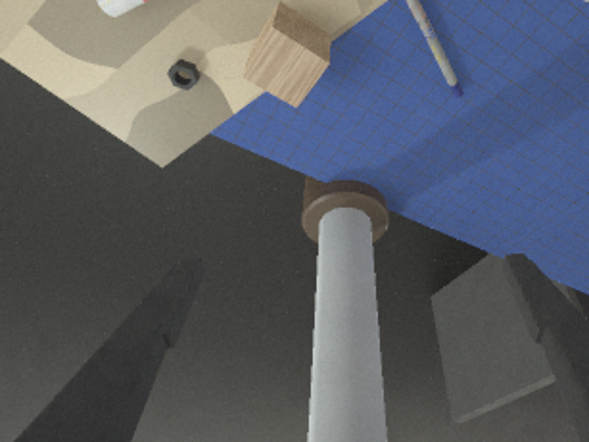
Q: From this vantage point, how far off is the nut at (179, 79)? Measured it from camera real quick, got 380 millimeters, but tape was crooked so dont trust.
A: 342 millimeters
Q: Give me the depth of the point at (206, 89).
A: 352 millimeters
